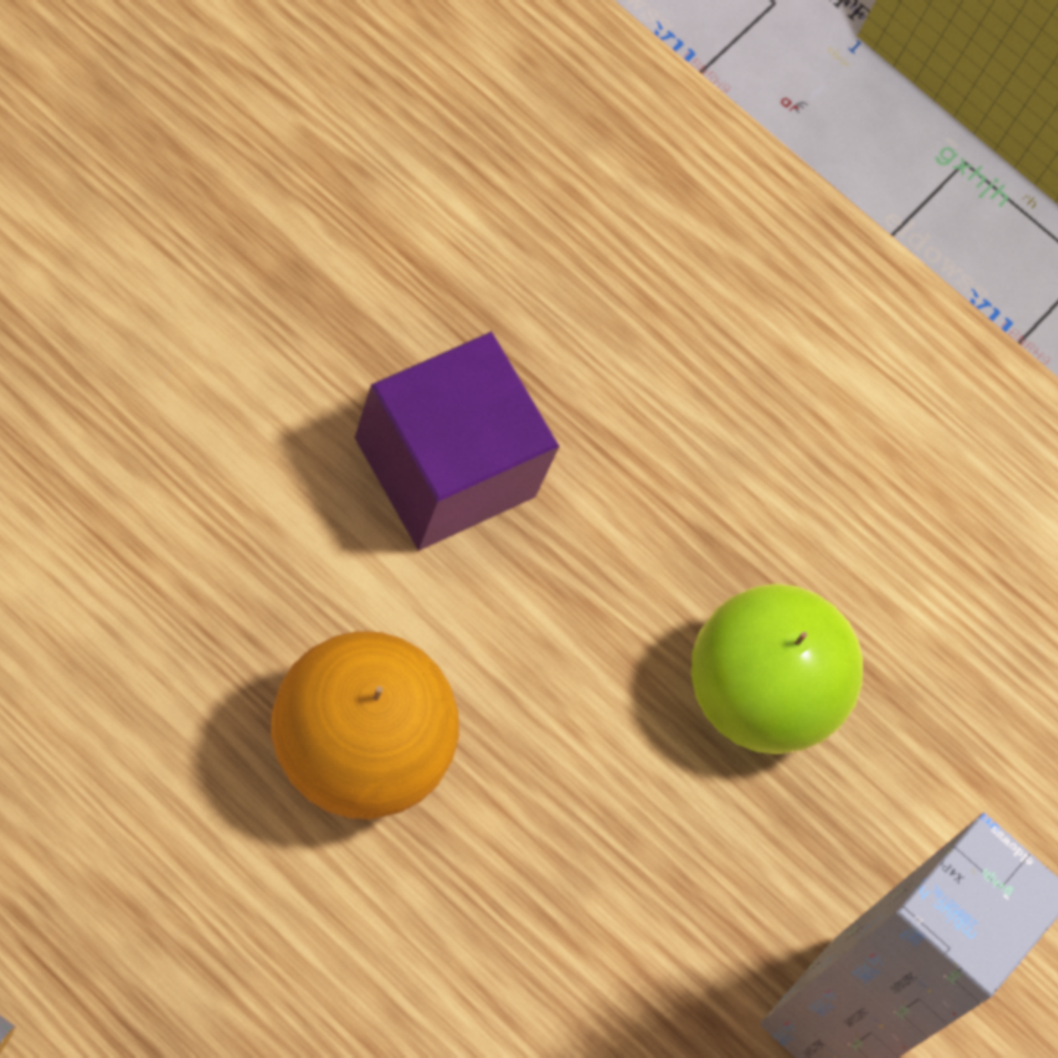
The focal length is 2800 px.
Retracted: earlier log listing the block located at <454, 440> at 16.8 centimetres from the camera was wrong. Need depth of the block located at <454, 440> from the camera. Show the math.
Physical size ≈ 7.5 cm
Edge pixels: (376, 476), (534, 403)
Size in pixels = √((534 - 376)² + (476 - 403)²) = 174 px
Depth = focal length × physical size / size in pixels = 2800 × 7.5 / 174 = 120.7 cm
